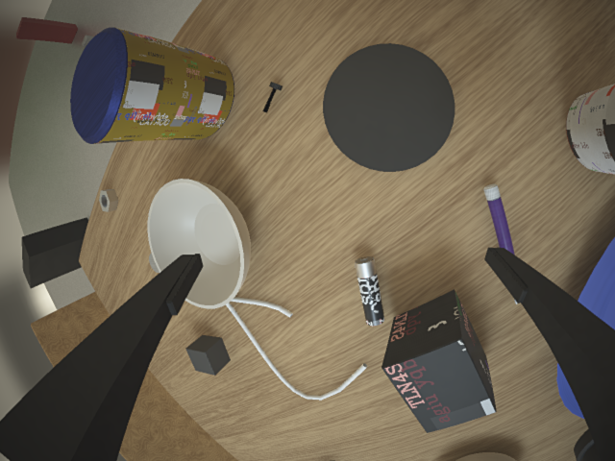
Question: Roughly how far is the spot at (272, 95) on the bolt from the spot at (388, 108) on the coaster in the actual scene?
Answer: ~8.4 cm

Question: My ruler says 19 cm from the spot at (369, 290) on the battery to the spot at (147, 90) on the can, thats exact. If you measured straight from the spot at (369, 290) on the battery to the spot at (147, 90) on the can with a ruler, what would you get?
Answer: 19 cm

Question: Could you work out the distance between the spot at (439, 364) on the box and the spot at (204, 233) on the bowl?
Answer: ~21.5 cm

